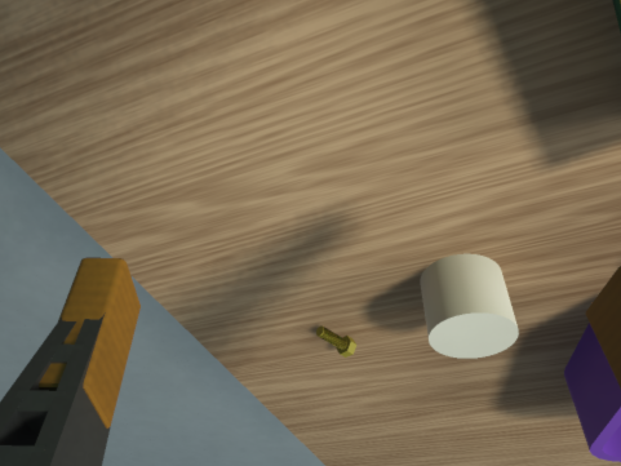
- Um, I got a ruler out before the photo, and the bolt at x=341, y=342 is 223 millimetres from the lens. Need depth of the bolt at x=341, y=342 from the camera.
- Along the camera's viewing axis, the bolt at x=341, y=342 is 223 millimetres out.
